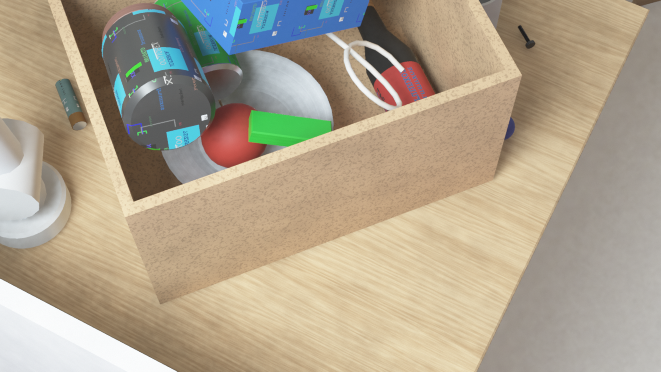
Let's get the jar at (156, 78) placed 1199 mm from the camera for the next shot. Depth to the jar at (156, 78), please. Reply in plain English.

Measured from the camera, the jar at (156, 78) is 991 mm away.

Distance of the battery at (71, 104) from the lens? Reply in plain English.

The range from the camera to the battery at (71, 104) is 1274 mm.

